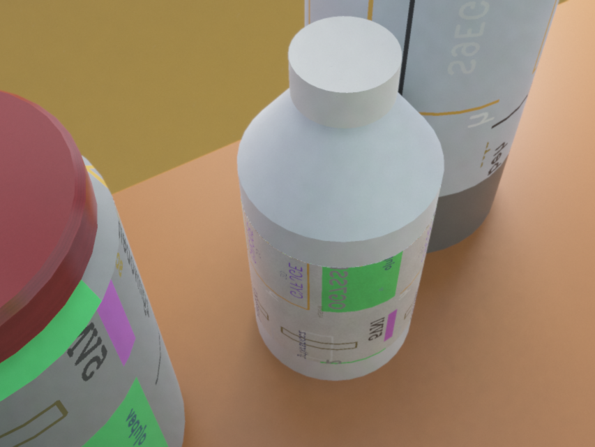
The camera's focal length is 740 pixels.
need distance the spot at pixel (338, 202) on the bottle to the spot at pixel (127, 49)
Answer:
167.1 cm.
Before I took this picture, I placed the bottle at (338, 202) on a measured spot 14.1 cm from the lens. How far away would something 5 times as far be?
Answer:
70.5 cm.
